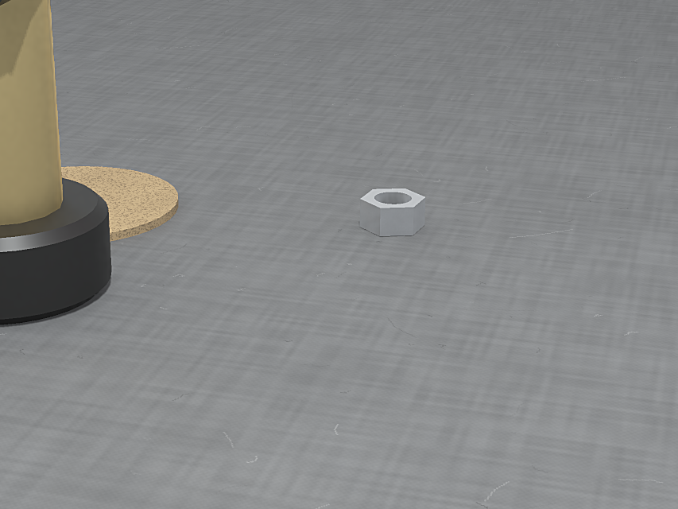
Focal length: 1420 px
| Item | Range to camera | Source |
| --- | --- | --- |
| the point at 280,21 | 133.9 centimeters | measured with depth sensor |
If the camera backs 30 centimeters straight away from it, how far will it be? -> 163.9 centimeters
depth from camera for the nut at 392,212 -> Around 80.4 centimeters
